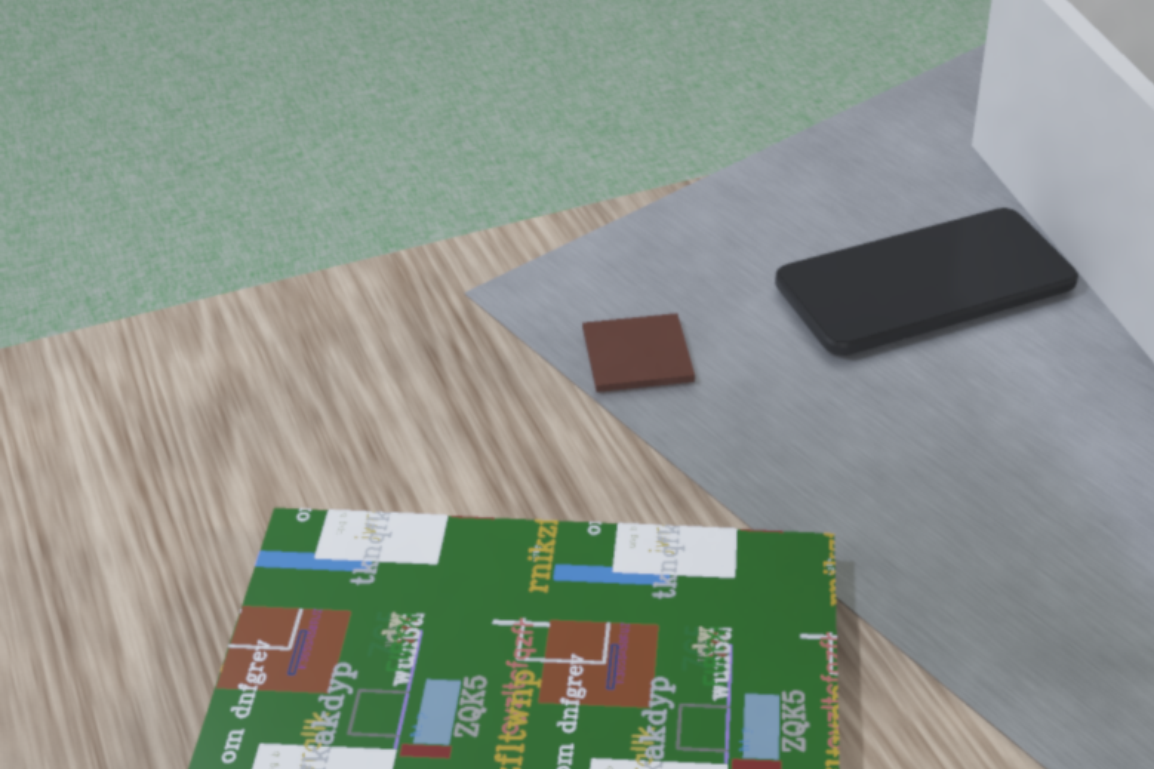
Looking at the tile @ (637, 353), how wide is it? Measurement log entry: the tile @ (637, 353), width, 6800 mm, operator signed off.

Roughly 46 mm. The 6800 mm figure must have the wrong number or unit.

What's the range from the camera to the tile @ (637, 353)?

862 mm

